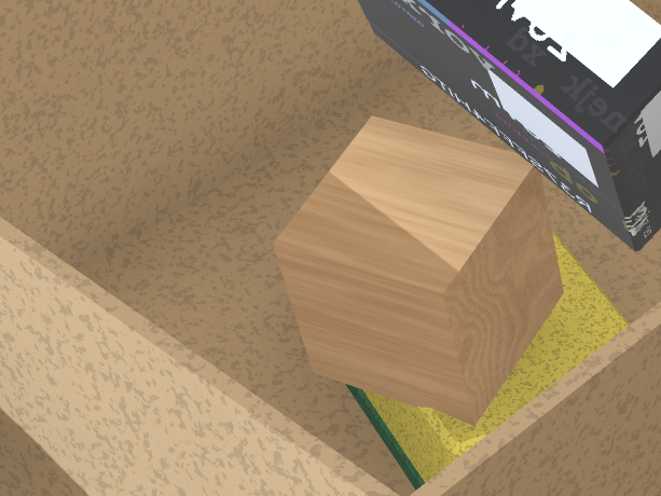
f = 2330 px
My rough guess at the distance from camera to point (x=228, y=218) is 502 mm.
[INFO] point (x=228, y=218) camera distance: 670 mm
